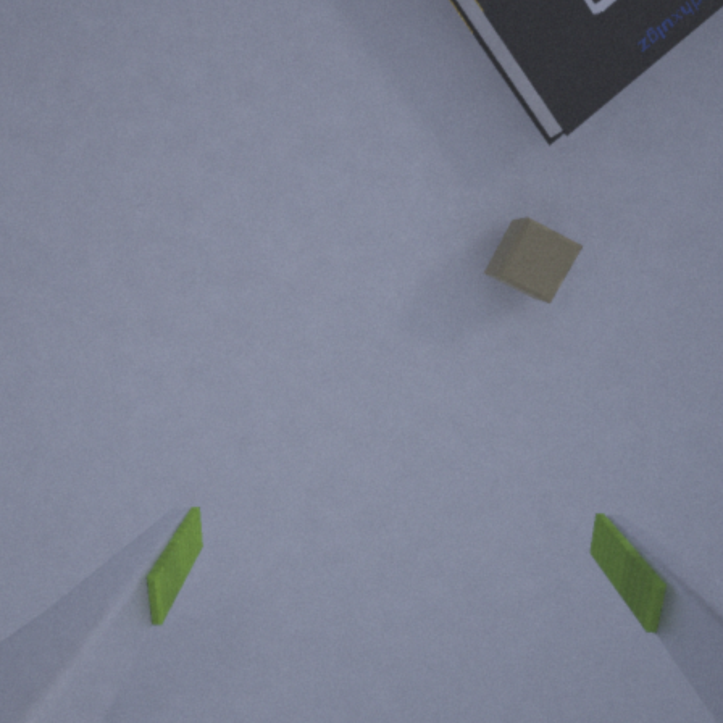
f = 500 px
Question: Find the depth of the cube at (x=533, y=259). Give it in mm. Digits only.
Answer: 161

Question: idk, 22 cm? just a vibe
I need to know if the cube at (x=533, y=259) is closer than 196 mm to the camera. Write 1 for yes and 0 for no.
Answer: 1

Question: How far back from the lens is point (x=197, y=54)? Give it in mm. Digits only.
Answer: 168

